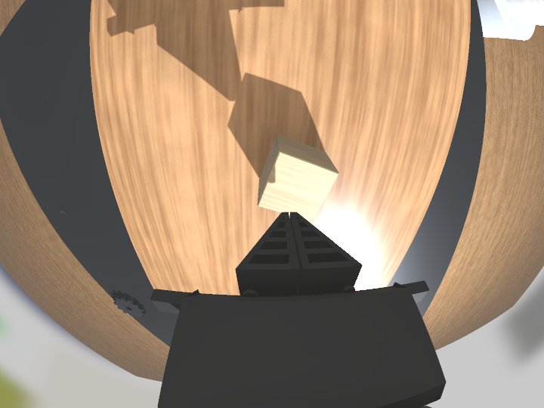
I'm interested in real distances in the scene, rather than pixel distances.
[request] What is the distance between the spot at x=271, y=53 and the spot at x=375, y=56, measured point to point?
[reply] About 72 mm, straight-line.
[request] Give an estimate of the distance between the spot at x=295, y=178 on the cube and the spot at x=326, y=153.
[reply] Just about 47 mm.
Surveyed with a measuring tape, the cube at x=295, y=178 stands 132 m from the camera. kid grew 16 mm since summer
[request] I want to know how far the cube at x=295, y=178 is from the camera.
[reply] 132 m can't be right. It looks like about 132 mm.
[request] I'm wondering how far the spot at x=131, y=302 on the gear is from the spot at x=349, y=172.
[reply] I get 334 mm.
